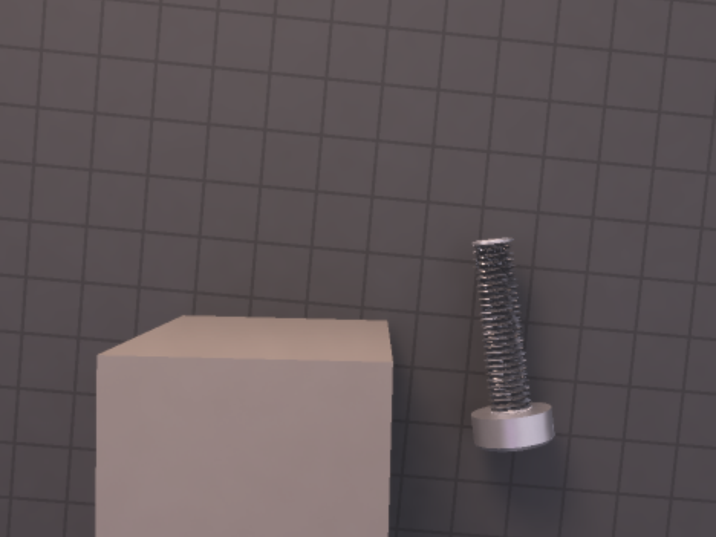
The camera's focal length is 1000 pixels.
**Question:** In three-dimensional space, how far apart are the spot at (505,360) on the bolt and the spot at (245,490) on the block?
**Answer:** about 98 mm

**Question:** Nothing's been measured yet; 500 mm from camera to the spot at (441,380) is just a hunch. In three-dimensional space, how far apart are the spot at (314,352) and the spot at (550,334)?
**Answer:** about 101 mm

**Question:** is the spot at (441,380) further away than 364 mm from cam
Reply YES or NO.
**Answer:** NO

